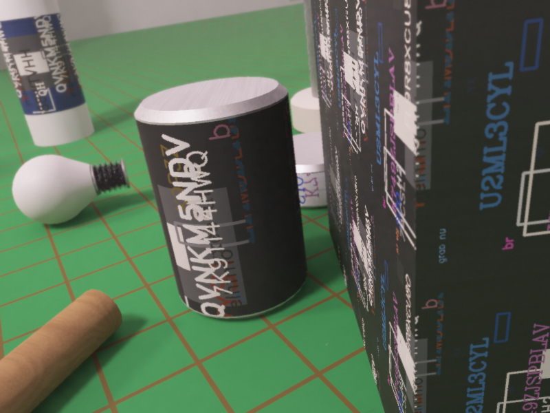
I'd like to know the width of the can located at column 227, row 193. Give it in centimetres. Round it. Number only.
7
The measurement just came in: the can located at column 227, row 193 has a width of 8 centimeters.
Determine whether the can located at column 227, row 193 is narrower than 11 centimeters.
Yes.
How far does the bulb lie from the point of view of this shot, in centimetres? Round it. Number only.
42
